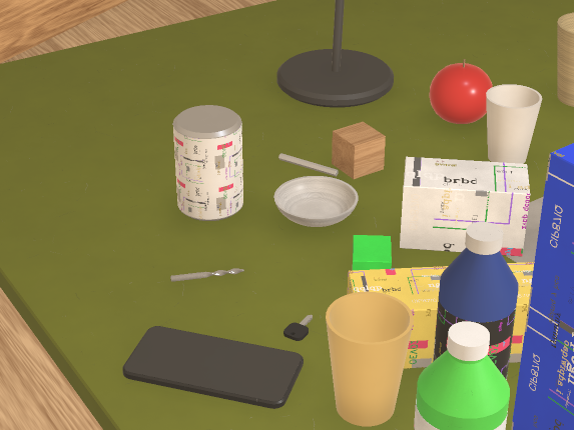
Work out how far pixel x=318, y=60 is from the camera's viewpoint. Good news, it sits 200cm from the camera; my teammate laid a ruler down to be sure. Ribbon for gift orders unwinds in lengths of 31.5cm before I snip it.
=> 200cm
